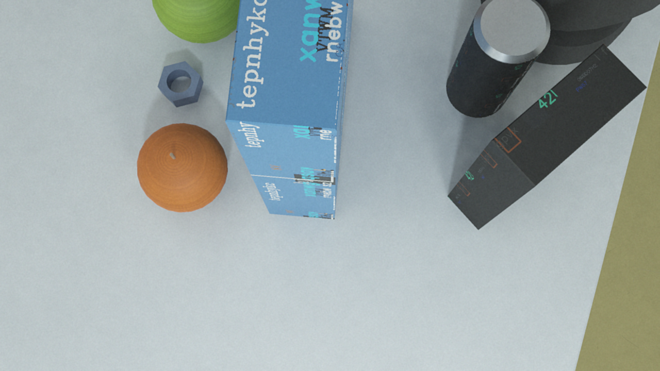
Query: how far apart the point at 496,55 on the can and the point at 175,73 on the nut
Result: 27.7 cm
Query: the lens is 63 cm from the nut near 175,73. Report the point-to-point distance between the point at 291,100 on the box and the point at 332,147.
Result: 4 cm
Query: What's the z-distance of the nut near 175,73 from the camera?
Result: 63 cm
